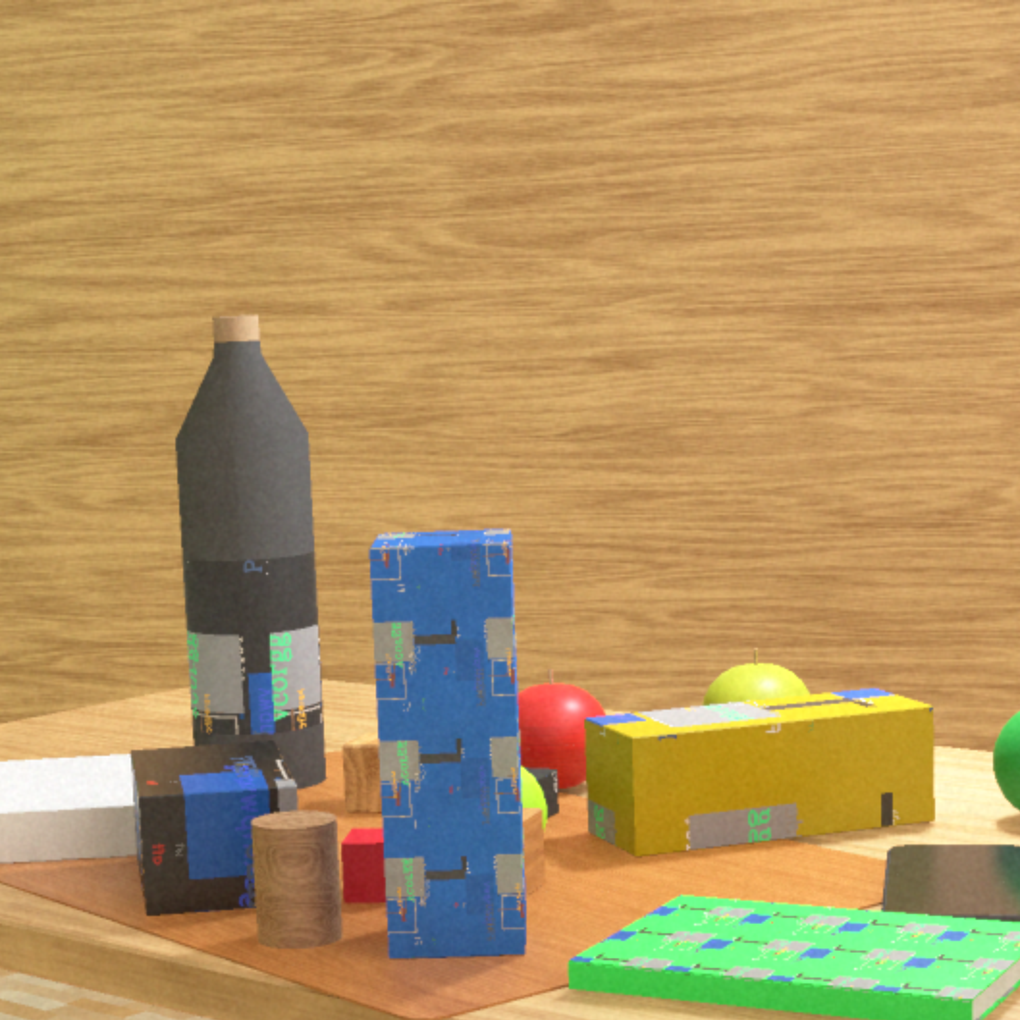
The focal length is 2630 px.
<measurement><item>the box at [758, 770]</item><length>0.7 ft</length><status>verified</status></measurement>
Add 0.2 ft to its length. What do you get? It works out to 0.9 ft.
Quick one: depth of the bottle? It's 5.8 ft away.
